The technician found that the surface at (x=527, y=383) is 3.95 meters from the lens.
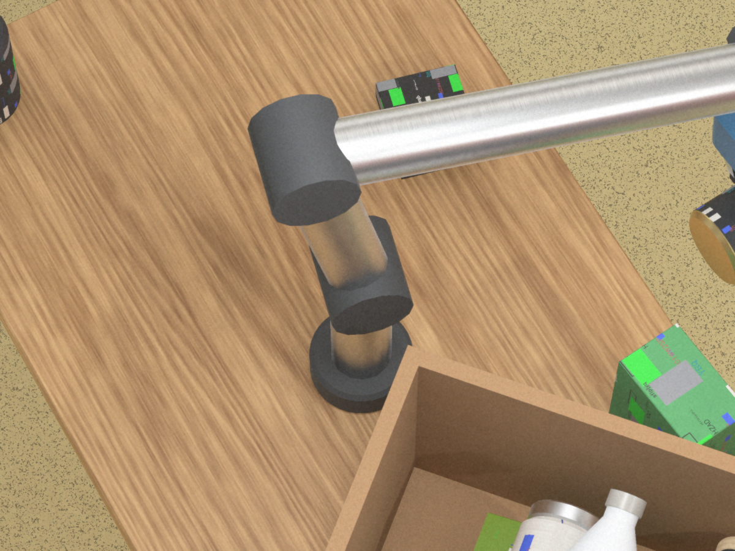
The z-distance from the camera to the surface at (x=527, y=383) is 3.95 meters.
